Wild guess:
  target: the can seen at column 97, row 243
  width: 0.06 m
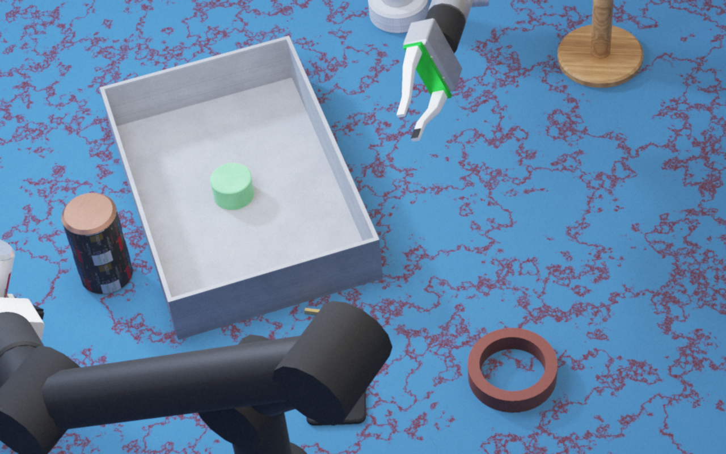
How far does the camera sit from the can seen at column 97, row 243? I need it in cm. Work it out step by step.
Actual span ≈ 6.4 cm
Opposite edges: (71, 250), (124, 236)
Span in pixels = √((124 - 71)² + (250 - 236)²) = 55 px
Focal length ≈ 1650 px
Depth = focal length · actual span / span in pixels = 1650 · 6.4 / 55 = 192.0 cm
